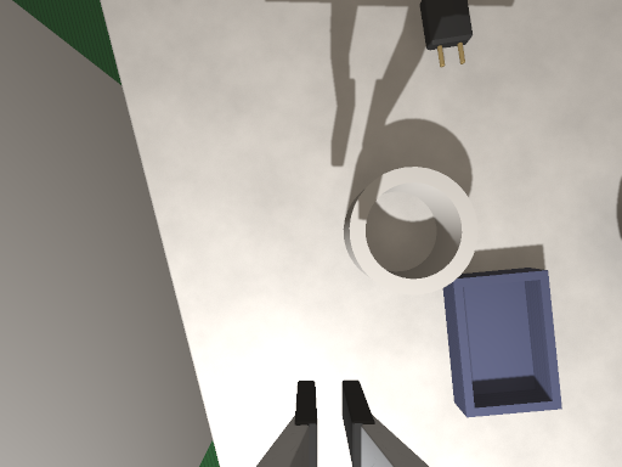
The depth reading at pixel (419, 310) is 0.28 metres.
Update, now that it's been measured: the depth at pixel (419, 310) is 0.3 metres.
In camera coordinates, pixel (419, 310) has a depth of 0.3 metres.
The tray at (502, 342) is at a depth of 0.3 metres.
